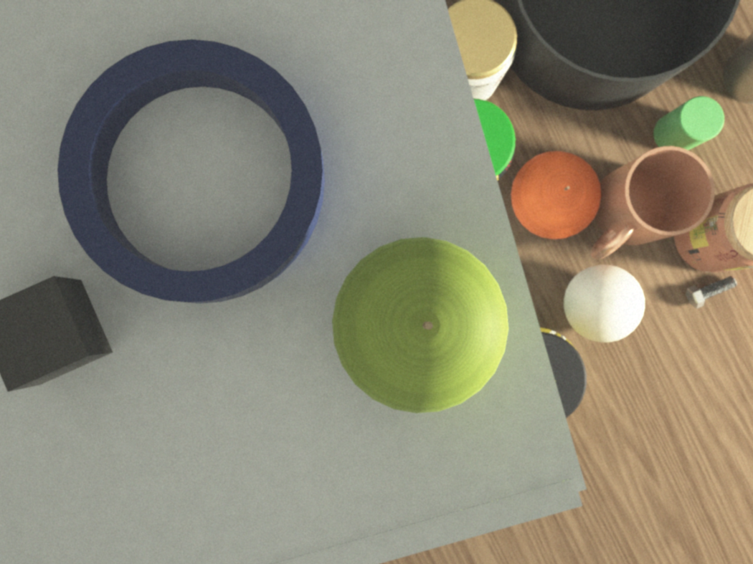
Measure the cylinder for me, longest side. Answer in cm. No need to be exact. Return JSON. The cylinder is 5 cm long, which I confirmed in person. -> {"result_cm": 5}
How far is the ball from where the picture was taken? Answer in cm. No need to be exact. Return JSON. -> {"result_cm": 57}
